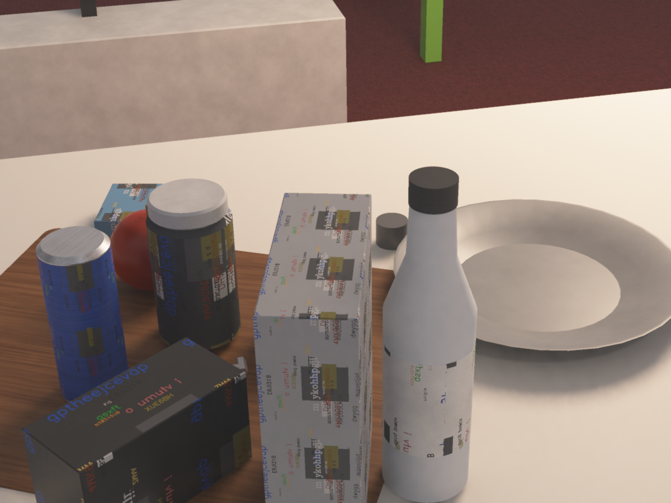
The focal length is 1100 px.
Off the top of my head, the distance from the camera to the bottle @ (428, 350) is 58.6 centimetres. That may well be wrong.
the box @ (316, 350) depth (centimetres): 59.8
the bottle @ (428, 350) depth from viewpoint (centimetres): 67.8
